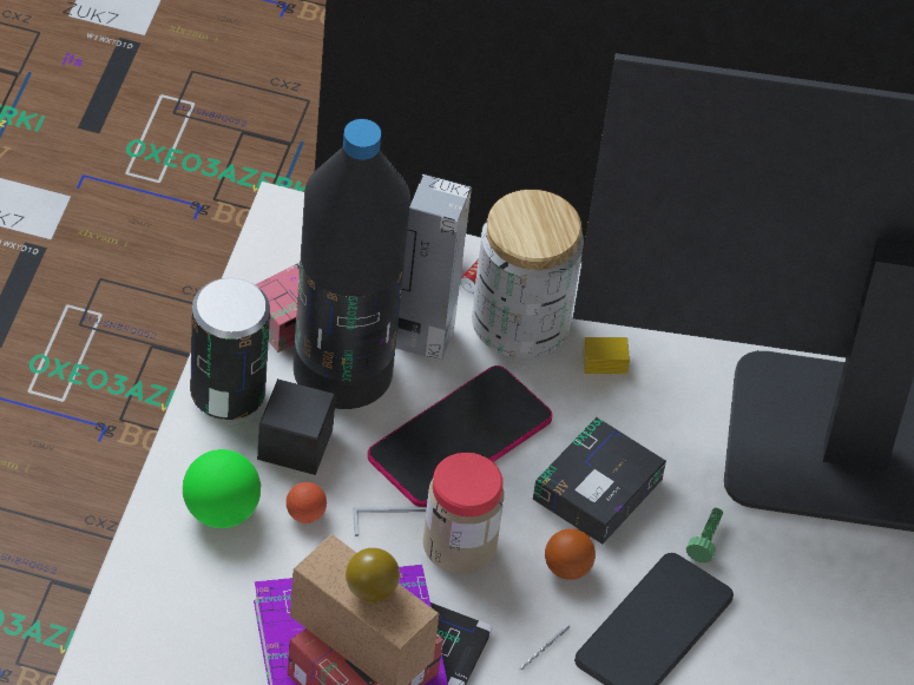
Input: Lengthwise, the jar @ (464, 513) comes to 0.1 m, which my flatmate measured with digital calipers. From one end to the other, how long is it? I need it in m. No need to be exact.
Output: 0.1 m
